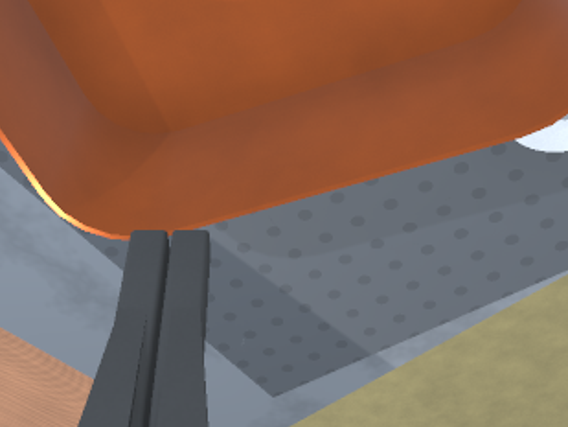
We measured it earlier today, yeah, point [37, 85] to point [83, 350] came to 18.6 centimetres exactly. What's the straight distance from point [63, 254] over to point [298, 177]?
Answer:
15 centimetres
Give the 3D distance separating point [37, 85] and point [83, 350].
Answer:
18.6 centimetres
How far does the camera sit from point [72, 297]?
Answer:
34.8 centimetres
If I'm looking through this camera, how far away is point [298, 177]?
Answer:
23.1 centimetres
